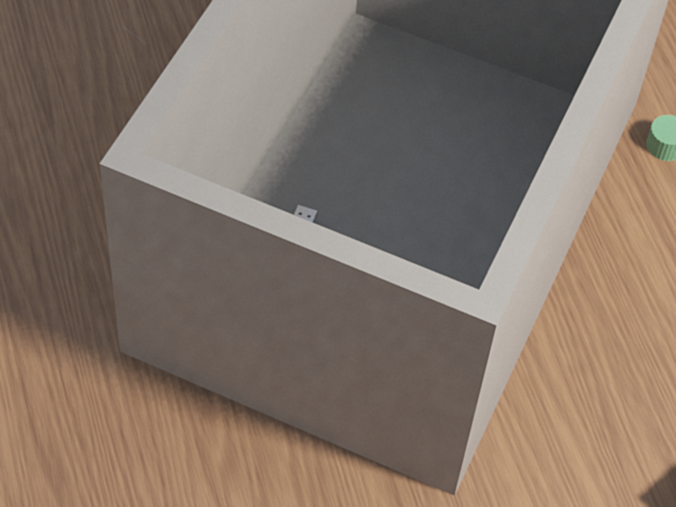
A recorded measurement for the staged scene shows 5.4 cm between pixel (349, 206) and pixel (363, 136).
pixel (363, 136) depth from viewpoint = 101.4 cm
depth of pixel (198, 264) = 81.4 cm
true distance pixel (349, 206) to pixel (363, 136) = 5.4 cm
